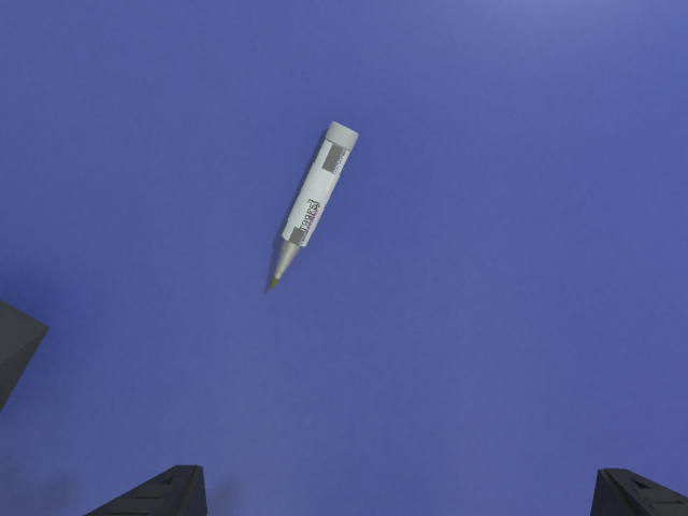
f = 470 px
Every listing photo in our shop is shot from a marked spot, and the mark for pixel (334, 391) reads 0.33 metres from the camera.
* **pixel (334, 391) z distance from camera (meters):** 0.33
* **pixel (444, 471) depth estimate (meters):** 0.35
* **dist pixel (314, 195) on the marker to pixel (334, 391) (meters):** 0.14
